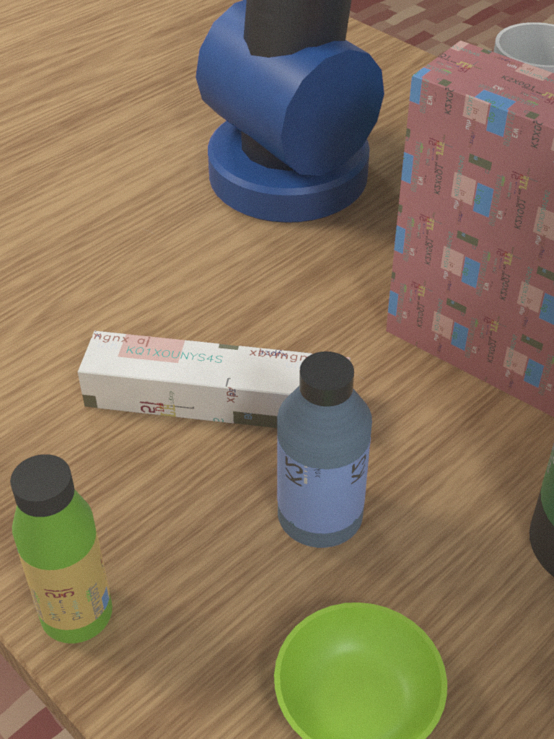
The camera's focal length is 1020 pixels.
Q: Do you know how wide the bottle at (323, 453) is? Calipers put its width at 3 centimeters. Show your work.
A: Actual span ≈ 3.0 cm (given)
There's nothing to calculate: the width is 3.0 cm.
